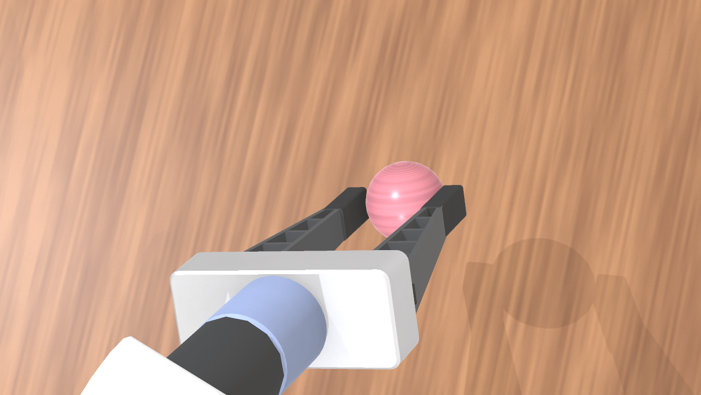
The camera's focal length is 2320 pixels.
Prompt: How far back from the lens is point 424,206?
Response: ~1.031m.

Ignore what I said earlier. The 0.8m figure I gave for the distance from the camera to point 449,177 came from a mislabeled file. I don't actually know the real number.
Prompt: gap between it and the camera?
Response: ~1.185m.

